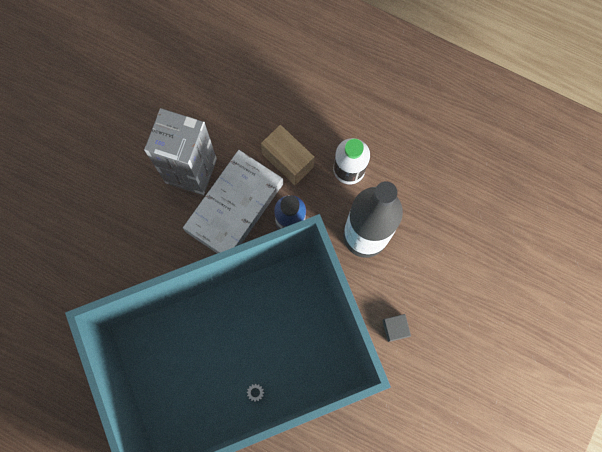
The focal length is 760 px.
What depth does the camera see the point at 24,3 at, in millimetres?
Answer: 1387 millimeters.
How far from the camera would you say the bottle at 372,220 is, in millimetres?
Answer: 1083 millimeters.
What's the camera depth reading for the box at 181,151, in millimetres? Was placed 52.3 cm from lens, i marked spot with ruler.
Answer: 523 millimeters.
